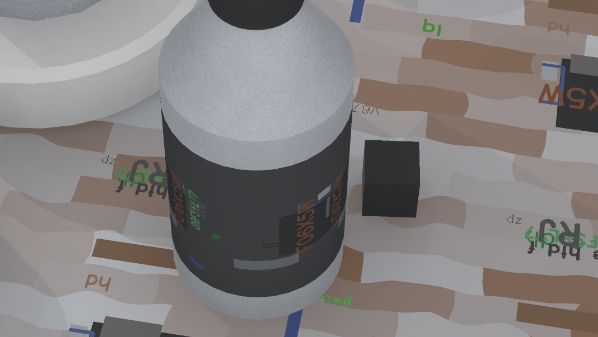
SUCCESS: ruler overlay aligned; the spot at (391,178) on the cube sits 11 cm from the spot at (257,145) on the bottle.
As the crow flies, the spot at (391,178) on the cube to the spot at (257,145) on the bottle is 11 cm.
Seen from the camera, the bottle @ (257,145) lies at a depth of 50.4 cm.
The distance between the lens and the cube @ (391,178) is 60.2 cm.
